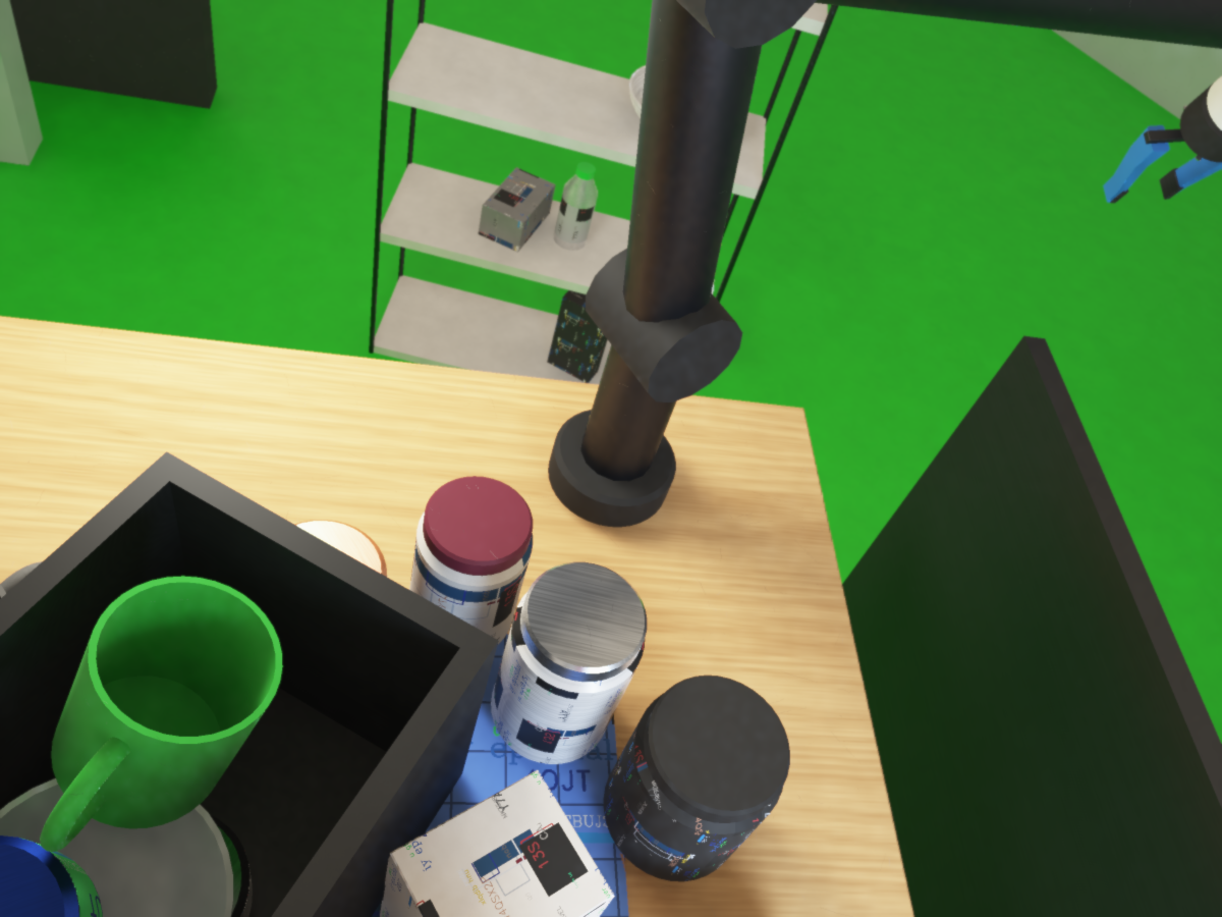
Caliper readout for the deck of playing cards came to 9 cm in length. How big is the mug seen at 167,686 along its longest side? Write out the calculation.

Depth: about 47.5 cm
Edge pixels: (122, 827), (214, 581)
Apparent size = sqrt((214 - 122)^2 + (827 - 581)^2) = 263 px
Focal length: about 1030 px
True size = depth * apparent size / focal length = 47.5 * 263 / 1030 = 12.1 cm
